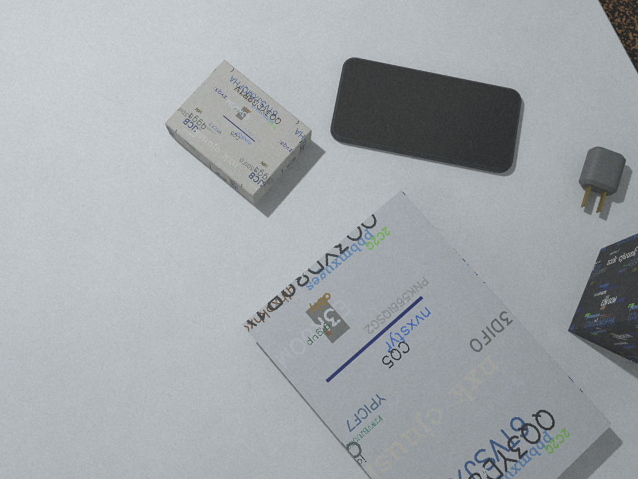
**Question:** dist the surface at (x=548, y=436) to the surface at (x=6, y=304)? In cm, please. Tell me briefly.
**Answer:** Roughly 40.7 cm in a straight line.

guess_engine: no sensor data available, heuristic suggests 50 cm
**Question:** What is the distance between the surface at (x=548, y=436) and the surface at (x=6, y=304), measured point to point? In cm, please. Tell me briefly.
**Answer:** Just about 40.7 cm.

